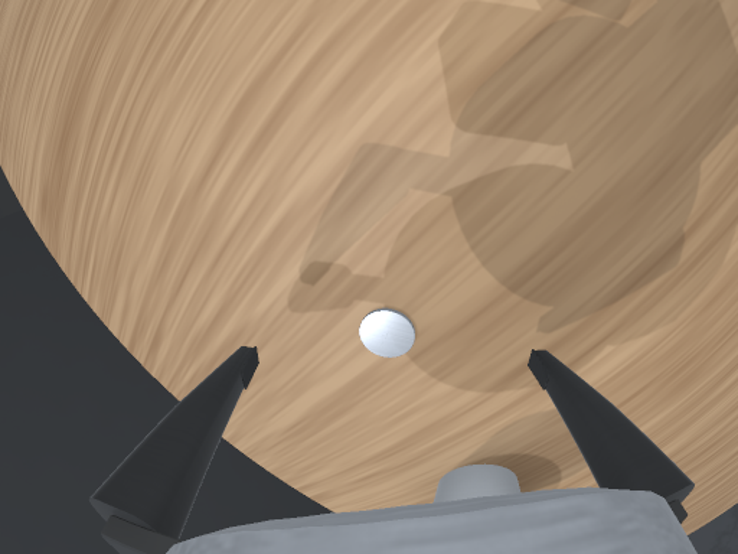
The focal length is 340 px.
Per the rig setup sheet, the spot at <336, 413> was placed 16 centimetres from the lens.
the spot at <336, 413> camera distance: 16 centimetres
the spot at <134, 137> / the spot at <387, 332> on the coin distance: 15 centimetres
